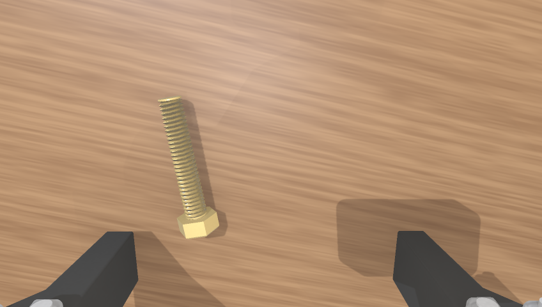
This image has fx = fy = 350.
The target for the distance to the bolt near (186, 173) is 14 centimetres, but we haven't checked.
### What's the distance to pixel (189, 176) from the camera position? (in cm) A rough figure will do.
12 centimetres

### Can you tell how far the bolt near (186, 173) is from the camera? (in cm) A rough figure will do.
12 centimetres

